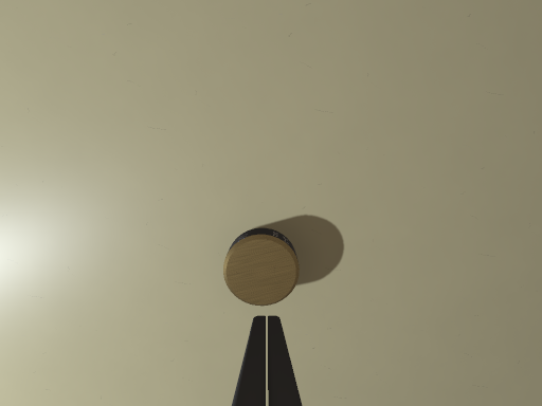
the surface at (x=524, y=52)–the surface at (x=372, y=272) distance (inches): 11.5
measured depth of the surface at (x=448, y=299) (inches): 12.6
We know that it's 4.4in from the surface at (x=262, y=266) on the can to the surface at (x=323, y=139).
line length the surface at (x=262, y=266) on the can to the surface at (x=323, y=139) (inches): 4.4
